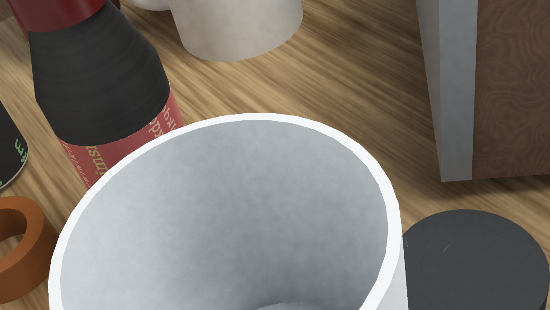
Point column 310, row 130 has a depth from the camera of 7 inches.
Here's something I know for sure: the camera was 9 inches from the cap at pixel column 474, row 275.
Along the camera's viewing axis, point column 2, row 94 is 15 inches out.
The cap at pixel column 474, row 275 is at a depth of 9 inches.
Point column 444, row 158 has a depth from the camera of 10 inches.
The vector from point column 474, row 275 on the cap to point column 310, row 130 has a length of 4 inches.
